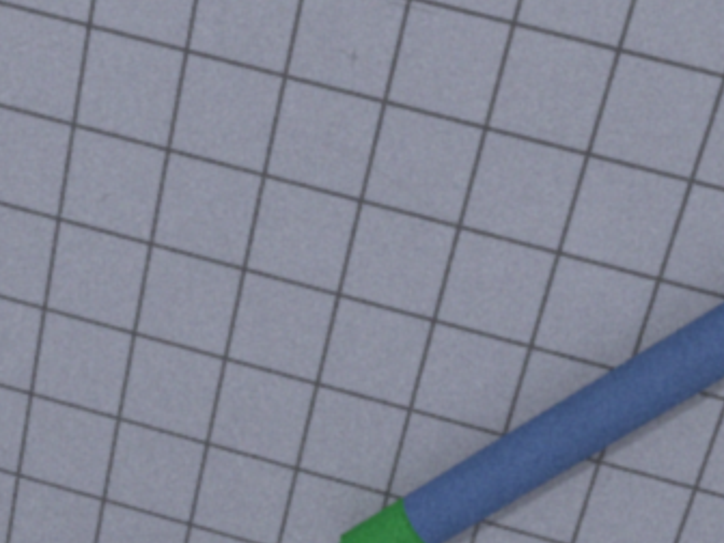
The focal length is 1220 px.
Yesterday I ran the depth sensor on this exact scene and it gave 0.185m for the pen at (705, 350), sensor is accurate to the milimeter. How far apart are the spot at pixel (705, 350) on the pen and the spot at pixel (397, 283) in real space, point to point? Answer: ~0.05m.
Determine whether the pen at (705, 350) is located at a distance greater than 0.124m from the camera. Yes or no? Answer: Yes.
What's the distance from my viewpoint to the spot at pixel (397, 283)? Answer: ~0.2m.
